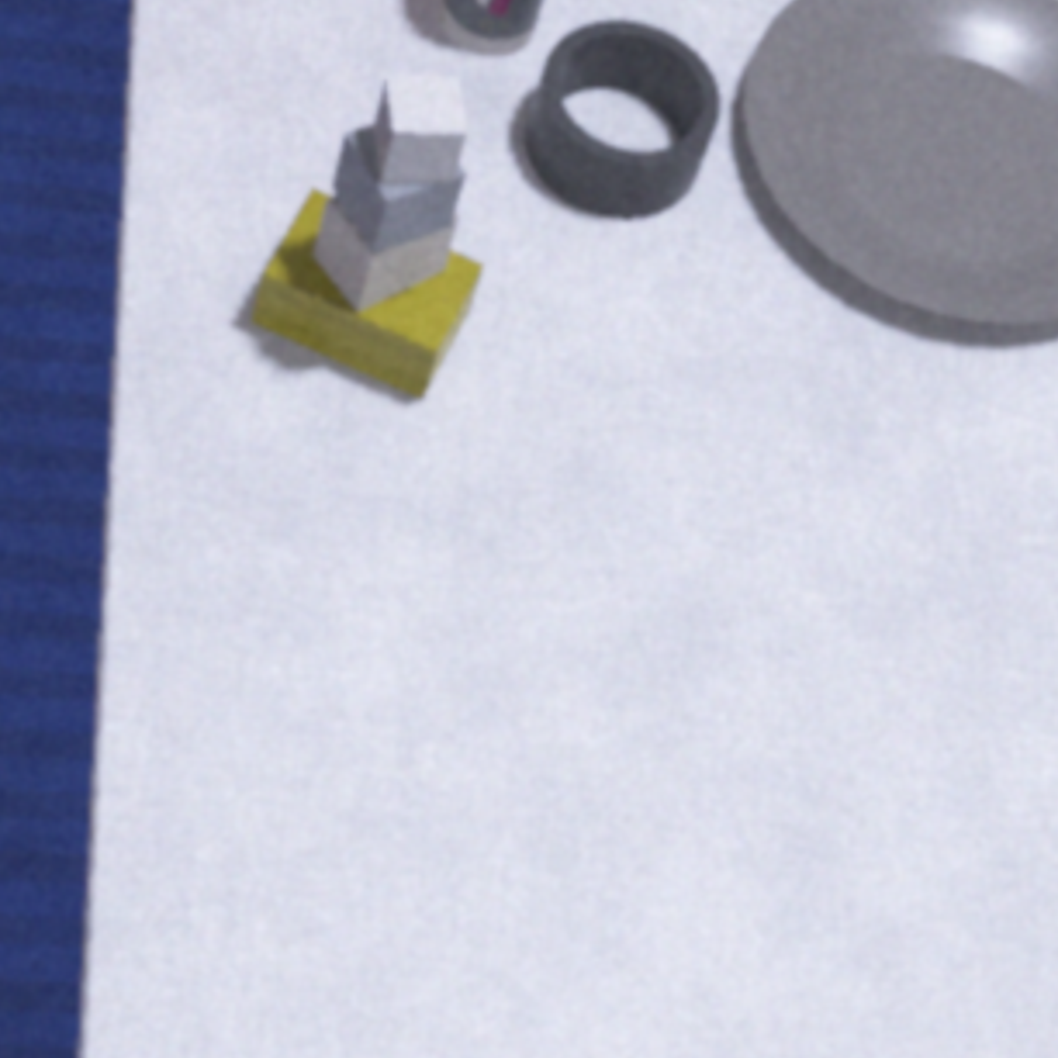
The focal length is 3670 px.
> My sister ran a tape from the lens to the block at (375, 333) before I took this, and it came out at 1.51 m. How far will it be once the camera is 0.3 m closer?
1.21 m
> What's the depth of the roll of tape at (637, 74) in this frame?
~1.64 m
